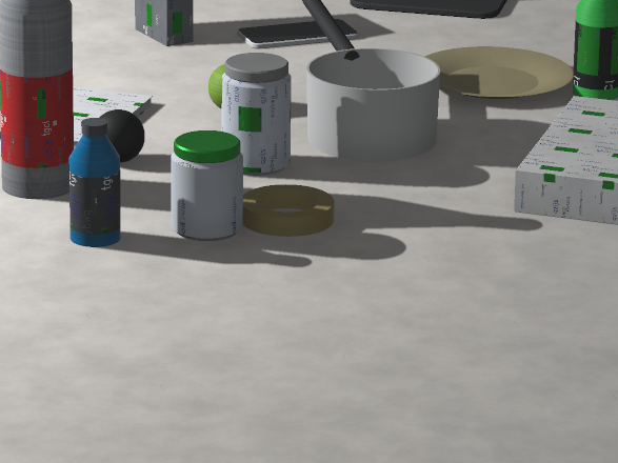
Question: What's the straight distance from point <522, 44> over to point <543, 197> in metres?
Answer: 0.68 metres.

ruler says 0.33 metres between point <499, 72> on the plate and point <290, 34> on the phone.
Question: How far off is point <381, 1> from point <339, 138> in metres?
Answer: 0.67 metres.

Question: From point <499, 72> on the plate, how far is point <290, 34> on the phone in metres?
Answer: 0.33 metres.

